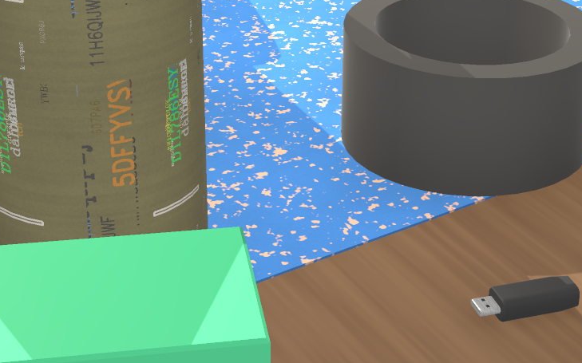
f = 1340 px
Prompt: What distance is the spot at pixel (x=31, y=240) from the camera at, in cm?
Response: 39.8

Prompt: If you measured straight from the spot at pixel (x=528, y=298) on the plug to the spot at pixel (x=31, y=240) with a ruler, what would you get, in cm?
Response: 15.5

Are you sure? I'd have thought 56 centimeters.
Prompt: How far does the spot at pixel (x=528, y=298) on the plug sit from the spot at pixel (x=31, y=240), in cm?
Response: 15.5

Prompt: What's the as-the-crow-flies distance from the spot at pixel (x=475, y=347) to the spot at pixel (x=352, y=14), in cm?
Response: 16.6

